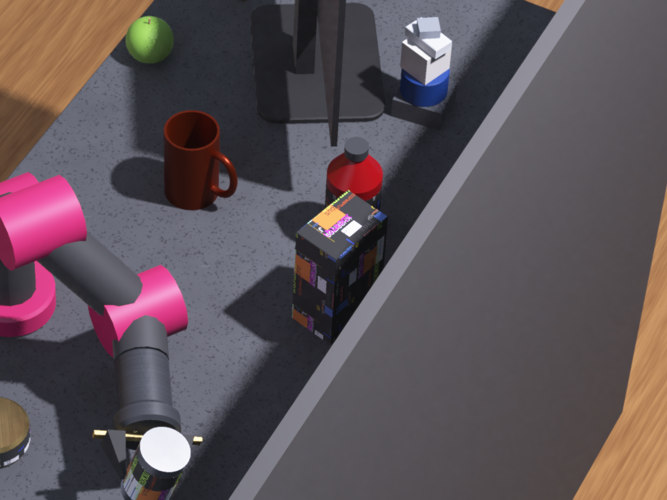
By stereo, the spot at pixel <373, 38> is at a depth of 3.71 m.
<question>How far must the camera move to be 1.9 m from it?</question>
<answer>1.81 m.</answer>
